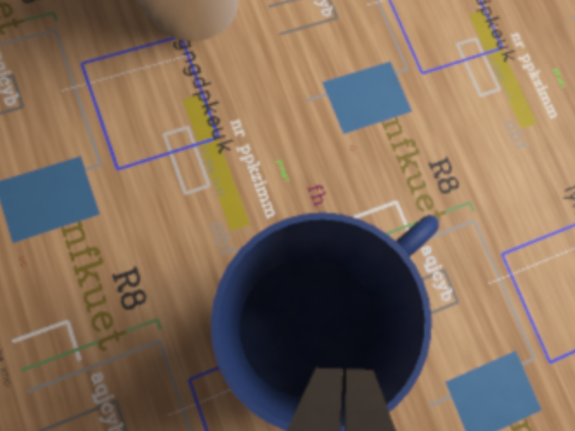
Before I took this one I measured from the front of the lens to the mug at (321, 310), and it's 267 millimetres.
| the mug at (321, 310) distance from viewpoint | 267 millimetres |
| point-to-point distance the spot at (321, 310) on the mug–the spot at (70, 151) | 157 millimetres |
